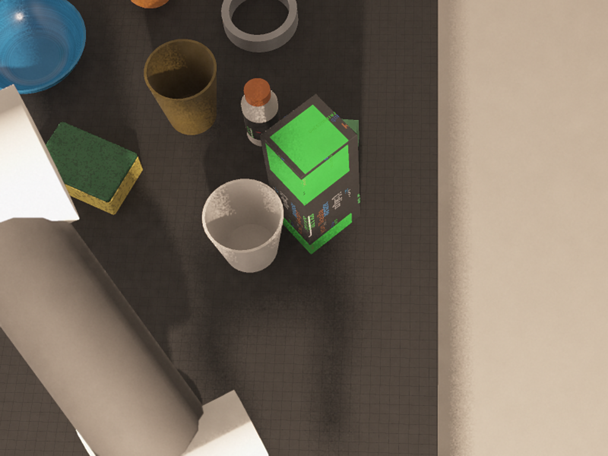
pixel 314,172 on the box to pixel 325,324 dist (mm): 207
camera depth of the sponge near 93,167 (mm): 1337
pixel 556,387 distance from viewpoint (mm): 2038
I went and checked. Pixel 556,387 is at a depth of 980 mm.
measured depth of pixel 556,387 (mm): 980
